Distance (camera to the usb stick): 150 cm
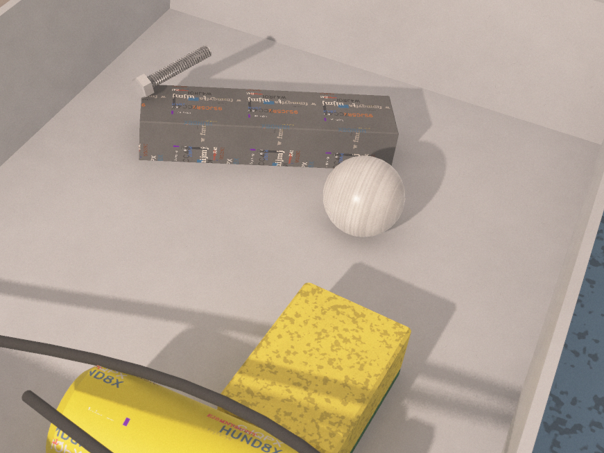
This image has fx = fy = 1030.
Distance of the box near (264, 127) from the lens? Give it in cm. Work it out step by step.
Actual span ~ 5.7 cm
Edge pixels: (267, 165), (270, 90)
Span in pixels = sqrt((270 - 267)**2 + (165 - 90)**2) = 75 px
Distance = focal length * actual span / span in pixels = 1030 * 5.7 / 75 = 78.3 cm
